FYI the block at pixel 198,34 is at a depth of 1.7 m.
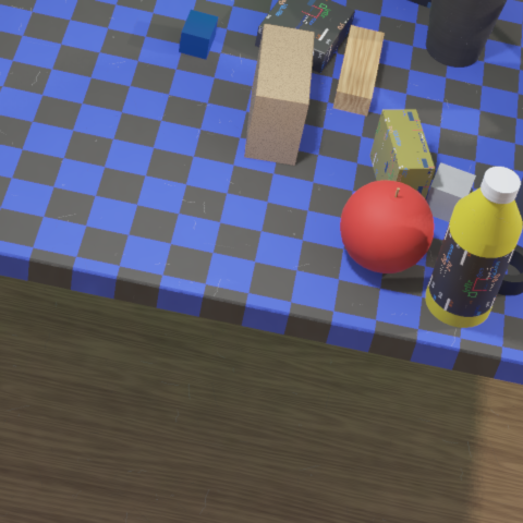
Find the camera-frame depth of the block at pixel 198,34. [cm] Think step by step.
Distance from the camera = 170.0 cm (as stated)
No estimate is needed, so the answer is 170.0 cm.
